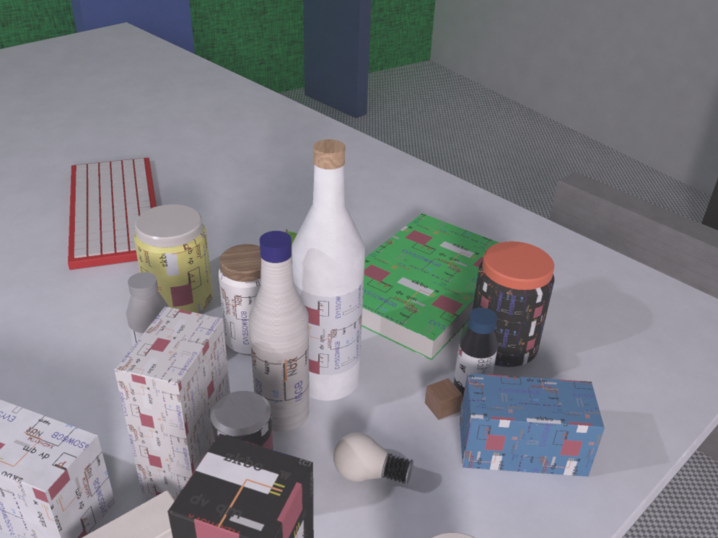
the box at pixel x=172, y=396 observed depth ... 0.618 metres
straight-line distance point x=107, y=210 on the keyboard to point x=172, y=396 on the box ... 0.586 metres
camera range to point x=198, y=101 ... 1.515 metres
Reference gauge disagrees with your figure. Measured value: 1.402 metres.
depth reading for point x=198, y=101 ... 1.402 metres
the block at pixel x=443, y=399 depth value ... 0.74 metres
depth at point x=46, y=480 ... 0.565 metres
